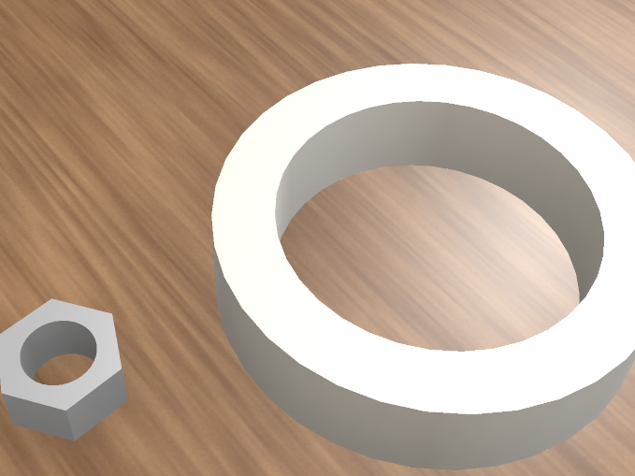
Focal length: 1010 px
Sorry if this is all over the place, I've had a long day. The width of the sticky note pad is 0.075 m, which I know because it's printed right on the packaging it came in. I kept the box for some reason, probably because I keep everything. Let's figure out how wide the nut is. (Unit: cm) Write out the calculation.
Distance from the camera ≈ 21.8 cm
Endpoints: (0, 380), (119, 359)
Size in the image = √((119 - 0)² + (380 - 359)²) = 121 px
True size = distance from the camera × size in the image / focal length = 21.8 × 121 / 1010 = 2.6 cm
